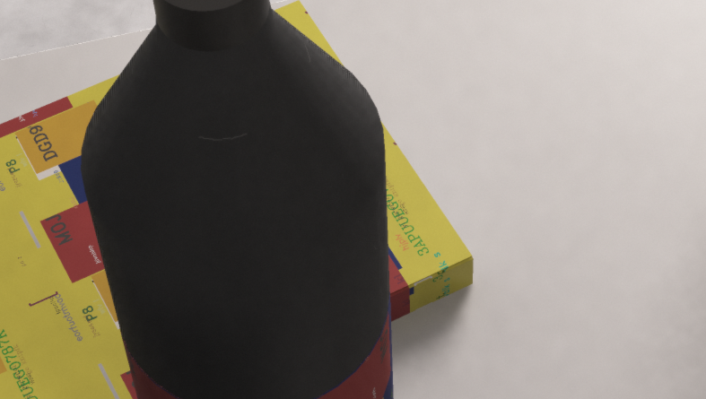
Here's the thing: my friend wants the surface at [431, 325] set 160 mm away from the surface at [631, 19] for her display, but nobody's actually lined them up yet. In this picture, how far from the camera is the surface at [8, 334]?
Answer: 769 mm
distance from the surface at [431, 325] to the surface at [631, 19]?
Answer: 188 mm
